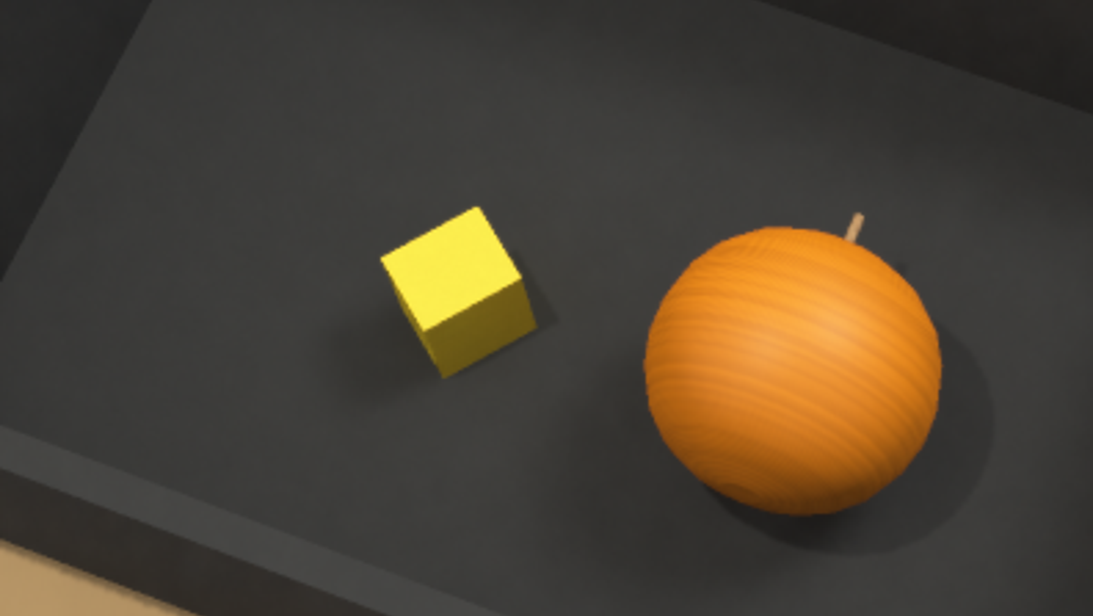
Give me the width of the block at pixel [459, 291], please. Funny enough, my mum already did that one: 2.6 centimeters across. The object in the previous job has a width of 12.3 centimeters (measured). 2.6 centimeters
